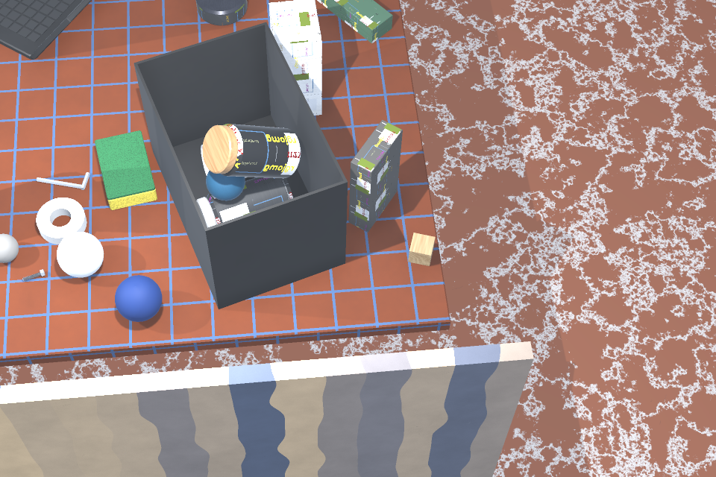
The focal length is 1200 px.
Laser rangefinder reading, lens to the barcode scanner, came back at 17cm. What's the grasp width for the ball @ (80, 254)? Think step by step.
Depth ≈ 172.0 cm
Endpoints: (57, 254), (103, 254)
Apparent size = 103 - 57 = 46 px
Real size = depth · apparent size / focal length = 172.0 · 46 / 1200 = 6.6 cm
